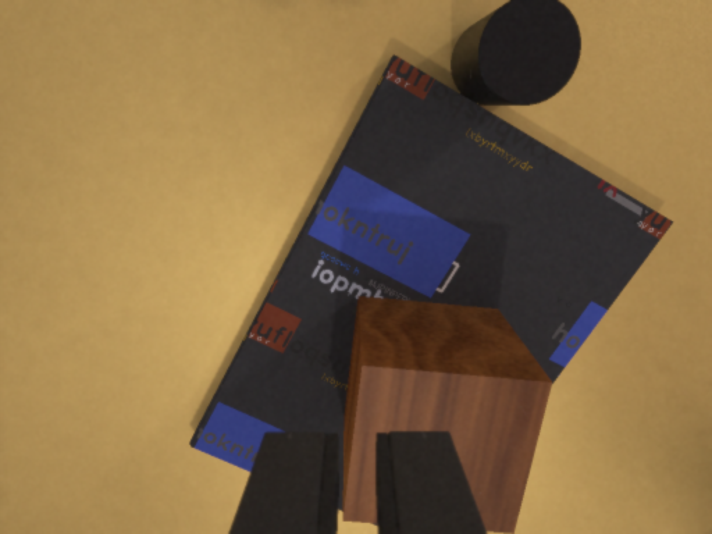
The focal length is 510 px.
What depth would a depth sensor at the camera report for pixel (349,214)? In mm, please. 182
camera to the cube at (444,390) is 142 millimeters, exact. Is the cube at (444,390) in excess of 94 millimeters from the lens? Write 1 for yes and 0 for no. 1
